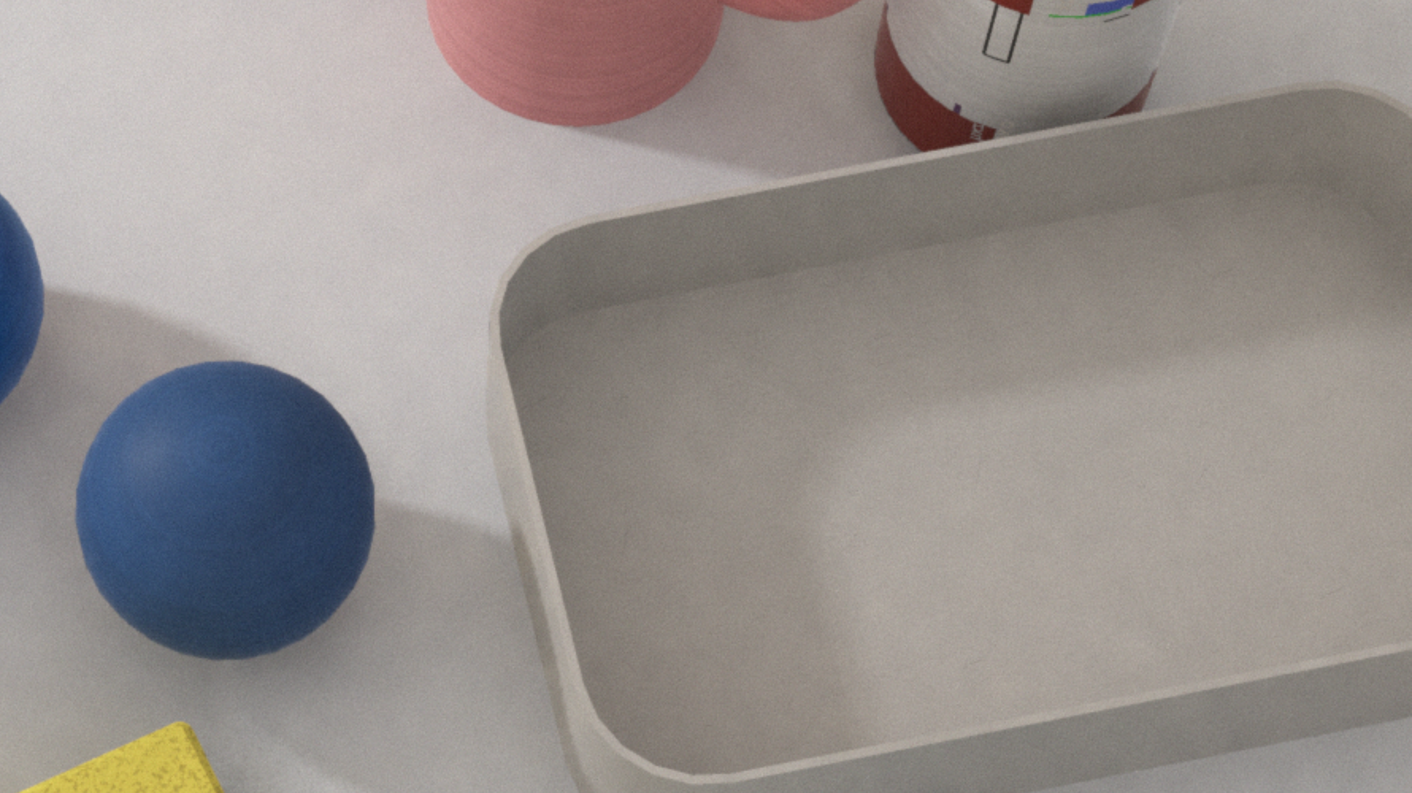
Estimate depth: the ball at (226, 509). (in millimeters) 804
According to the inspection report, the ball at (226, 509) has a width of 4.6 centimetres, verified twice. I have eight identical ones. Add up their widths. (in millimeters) 368
